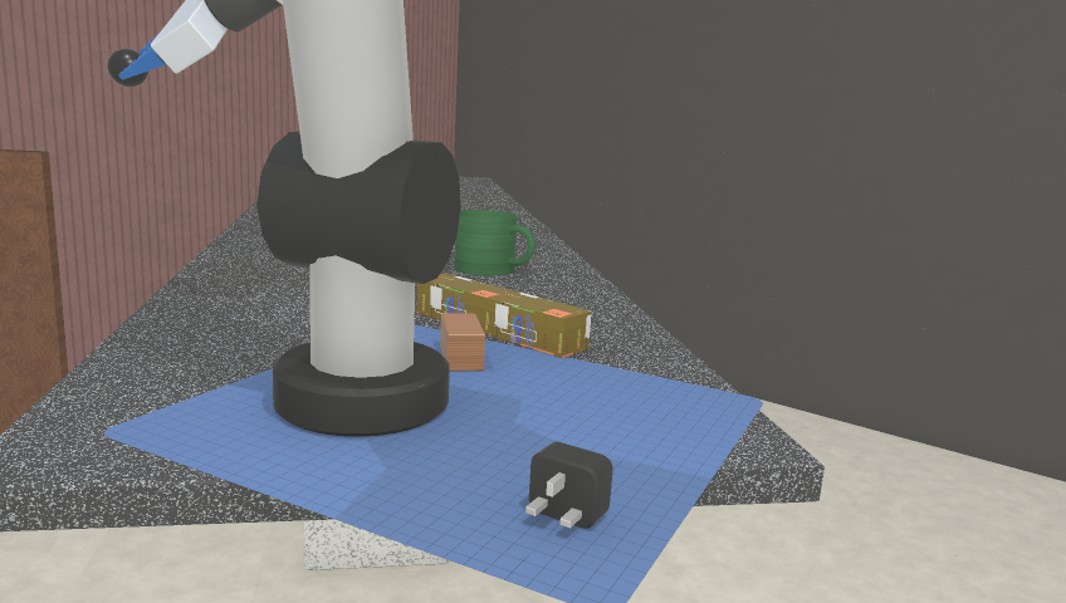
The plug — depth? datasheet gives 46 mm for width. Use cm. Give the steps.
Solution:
Real size = 4.6 cm (as stated)
Edges: (530, 481), (610, 490)
Size in the image = √((610 - 530)² + (490 - 481)²) = 81 px
Focal length ≈ 810 px
Distance from the camera = focal length · real size / size in the image = 810 · 4.6 / 81 = 46.0 cm
